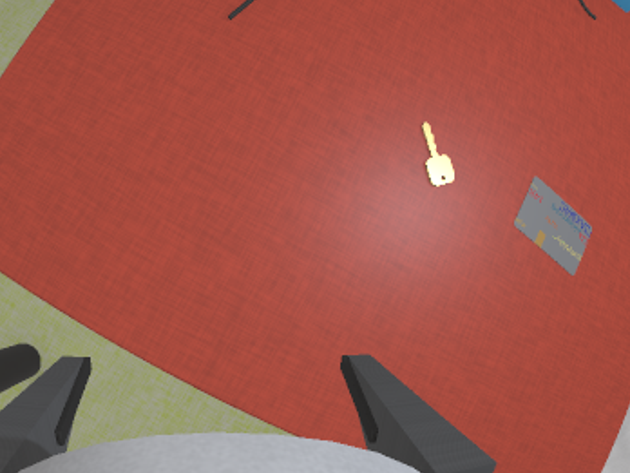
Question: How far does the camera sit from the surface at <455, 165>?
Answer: 413 millimetres

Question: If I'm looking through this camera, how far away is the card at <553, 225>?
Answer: 431 millimetres

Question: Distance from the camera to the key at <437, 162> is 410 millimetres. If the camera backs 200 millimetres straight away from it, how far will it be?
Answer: 610 millimetres

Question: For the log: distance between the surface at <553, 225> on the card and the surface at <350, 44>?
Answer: 249 millimetres

